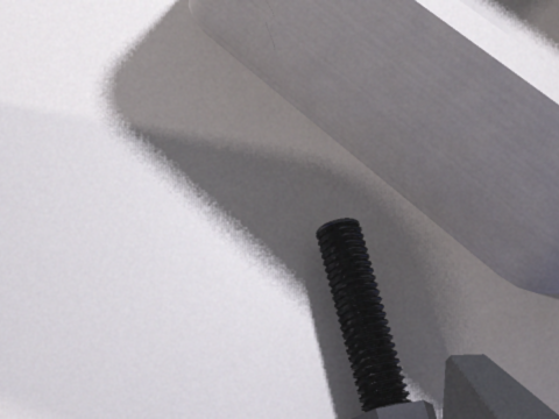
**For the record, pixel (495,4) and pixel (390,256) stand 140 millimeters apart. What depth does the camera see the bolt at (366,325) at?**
approx. 227 millimeters

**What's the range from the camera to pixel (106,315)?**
approx. 238 millimeters

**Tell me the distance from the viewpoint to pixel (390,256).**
approx. 262 millimeters

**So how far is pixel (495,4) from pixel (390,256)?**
140 millimeters

